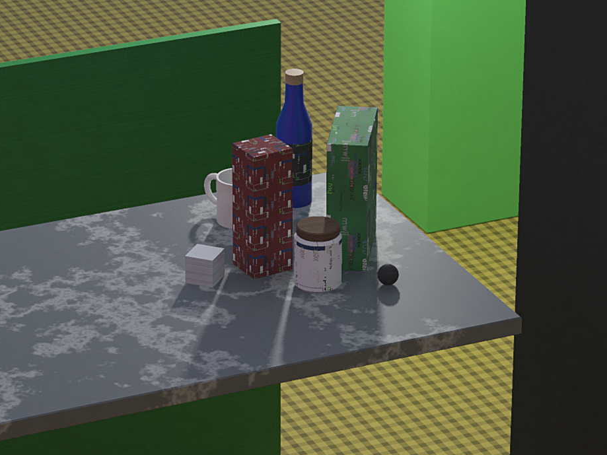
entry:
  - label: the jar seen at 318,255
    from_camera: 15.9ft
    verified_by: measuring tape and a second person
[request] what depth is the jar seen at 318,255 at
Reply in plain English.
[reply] The distance between the lens and the jar seen at 318,255 is 15.9ft.
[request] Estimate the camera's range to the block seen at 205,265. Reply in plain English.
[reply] The z-distance from the camera to the block seen at 205,265 is 16ft.
